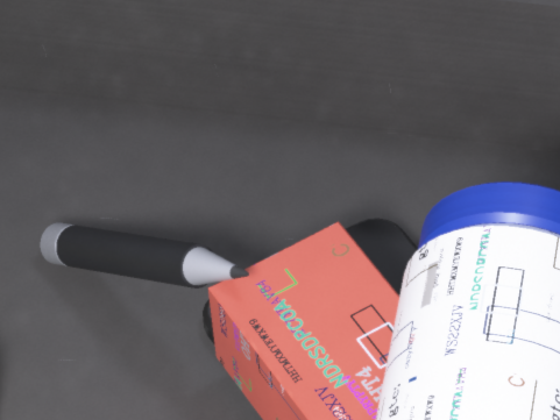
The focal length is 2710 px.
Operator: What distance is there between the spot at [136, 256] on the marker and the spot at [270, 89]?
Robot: approximately 10.3 centimetres
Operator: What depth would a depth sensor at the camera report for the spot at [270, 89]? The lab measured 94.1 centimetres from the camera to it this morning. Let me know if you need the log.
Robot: 94.1 centimetres
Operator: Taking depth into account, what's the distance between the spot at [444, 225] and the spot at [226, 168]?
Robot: approximately 17.1 centimetres
